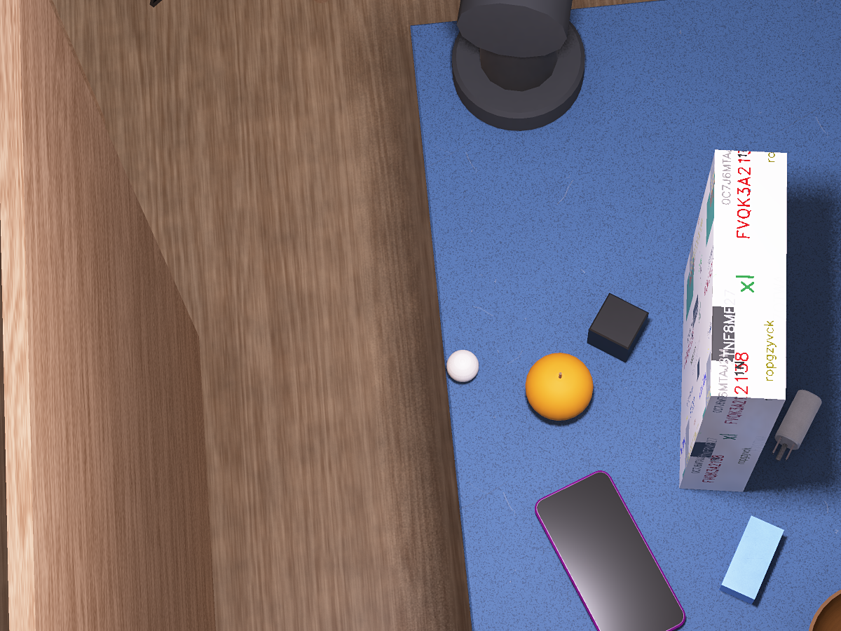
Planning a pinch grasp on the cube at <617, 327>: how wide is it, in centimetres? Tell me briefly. For the cube at <617, 327>, the width is 4 cm.
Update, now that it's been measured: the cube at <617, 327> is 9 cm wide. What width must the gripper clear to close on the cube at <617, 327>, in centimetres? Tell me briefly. The physical width of the cube at <617, 327> comes out to 9 cm.
